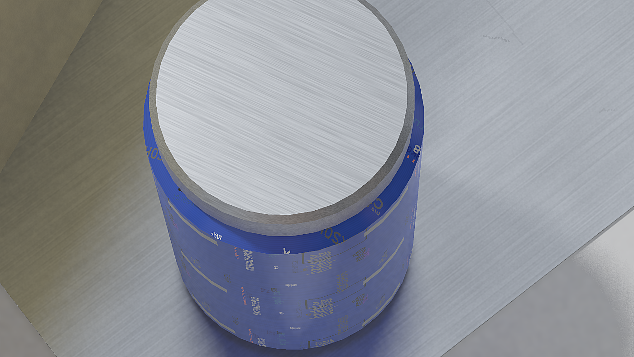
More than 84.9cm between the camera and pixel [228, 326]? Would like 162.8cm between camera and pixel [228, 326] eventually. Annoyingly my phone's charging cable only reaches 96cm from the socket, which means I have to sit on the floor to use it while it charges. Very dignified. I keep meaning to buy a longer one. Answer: No.
